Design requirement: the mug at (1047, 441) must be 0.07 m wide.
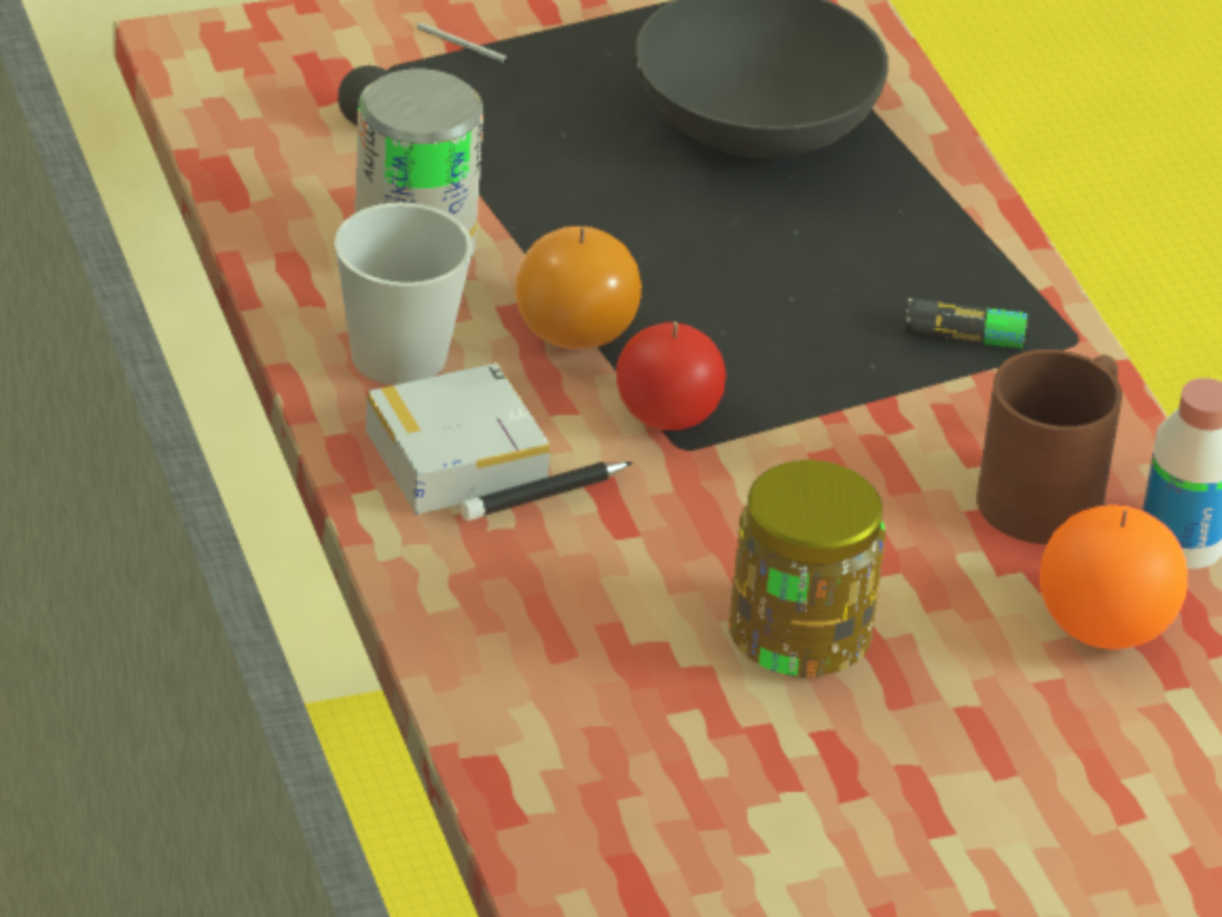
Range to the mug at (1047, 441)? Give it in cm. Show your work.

Actual span ≈ 7.0 cm
Edge pixels: (985, 436), (1110, 455)
Span in the image = sqrt((1110 - 985)^2 + (455 - 436)^2) = 126 px
Focal length ≈ 4440 px
Depth = focal length * actual span / span in the image = 4440 * 7.0 / 126 = 246.7 cm
